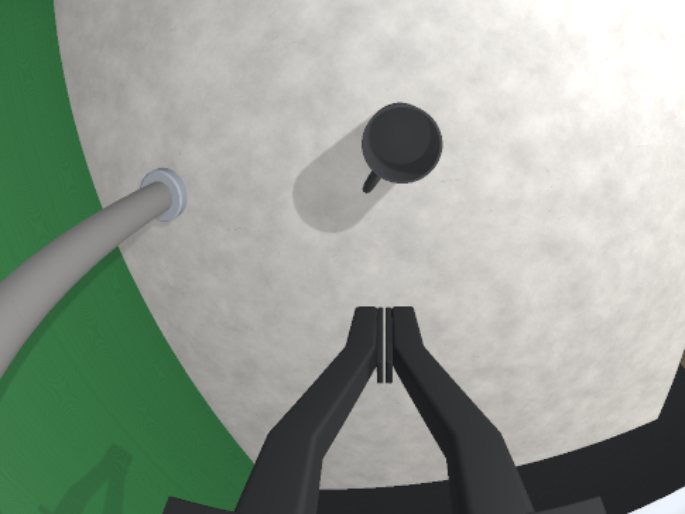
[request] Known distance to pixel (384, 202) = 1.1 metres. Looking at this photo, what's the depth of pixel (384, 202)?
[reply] 1.1 metres
